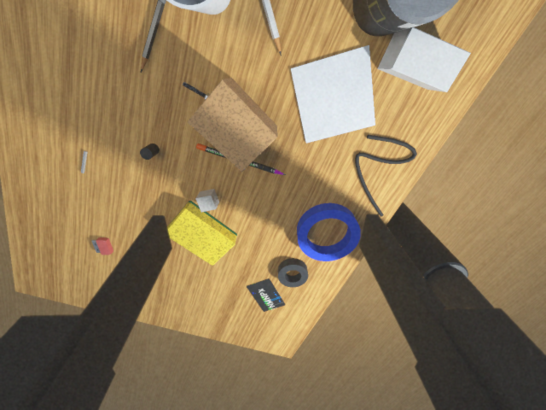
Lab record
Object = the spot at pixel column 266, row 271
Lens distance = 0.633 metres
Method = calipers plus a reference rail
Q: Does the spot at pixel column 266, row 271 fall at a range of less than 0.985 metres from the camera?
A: Yes.
